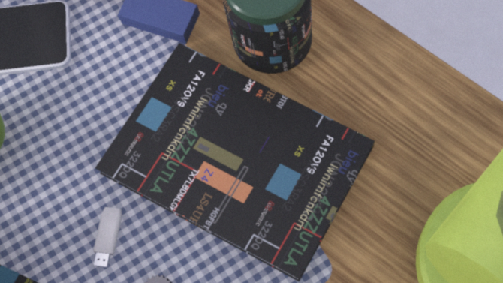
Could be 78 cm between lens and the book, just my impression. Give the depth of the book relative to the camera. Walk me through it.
Real span ≈ 21.4 cm
Edge pixels: (138, 103), (337, 211)
Span in the image = √((337 - 138)² + (211 - 103)²) = 226 px
Focal length ≈ 770 px
Distance from the camera = focal length · real span / span in the image = 770 · 21.4 / 226 = 72.9 cm
